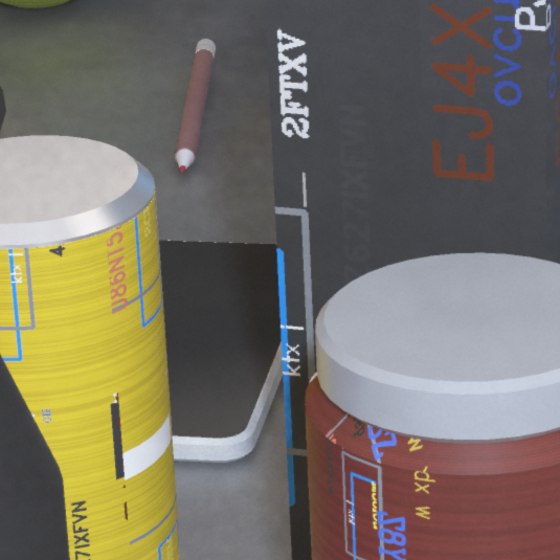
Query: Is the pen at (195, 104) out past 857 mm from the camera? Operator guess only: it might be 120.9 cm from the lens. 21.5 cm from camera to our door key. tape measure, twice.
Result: yep
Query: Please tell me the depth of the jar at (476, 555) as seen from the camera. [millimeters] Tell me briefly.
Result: 634 mm.
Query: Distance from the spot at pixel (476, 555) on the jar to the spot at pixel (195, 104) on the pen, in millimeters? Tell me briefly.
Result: That's roughly 492 mm.
